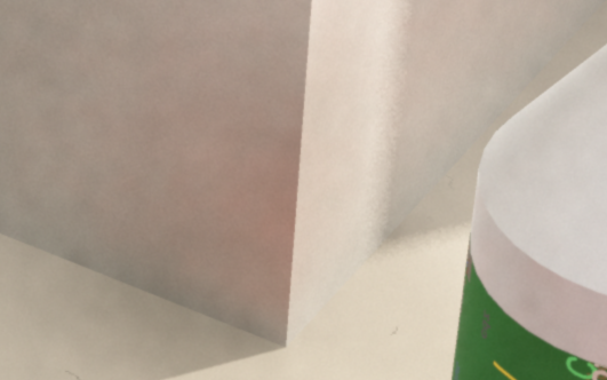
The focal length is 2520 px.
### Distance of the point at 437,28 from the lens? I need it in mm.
About 595 mm from the camera.

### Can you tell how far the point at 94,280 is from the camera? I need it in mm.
Roughly 591 mm from the viewpoint.

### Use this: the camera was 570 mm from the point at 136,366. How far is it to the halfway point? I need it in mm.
It works out to 285 mm.

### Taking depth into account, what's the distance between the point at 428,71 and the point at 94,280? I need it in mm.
It comes to 94 mm.

